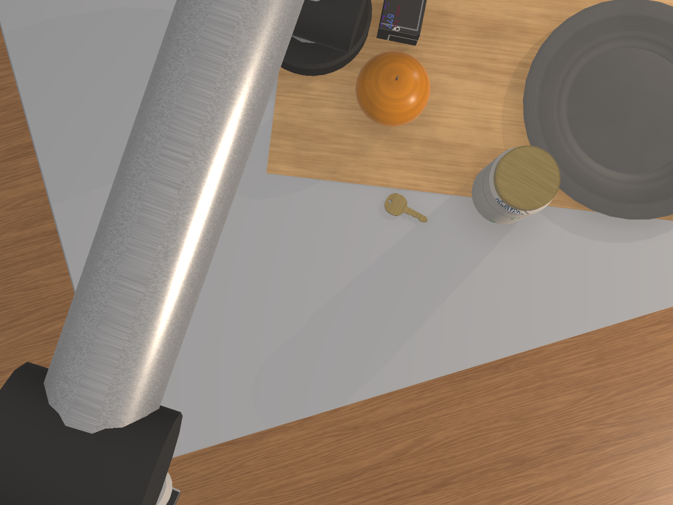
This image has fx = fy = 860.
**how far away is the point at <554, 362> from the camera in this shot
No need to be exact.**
~175 cm.

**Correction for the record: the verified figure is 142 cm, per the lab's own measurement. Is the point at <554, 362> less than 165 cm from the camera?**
Yes.

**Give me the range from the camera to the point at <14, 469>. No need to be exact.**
~43 cm.

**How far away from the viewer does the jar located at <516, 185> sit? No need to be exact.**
~71 cm.

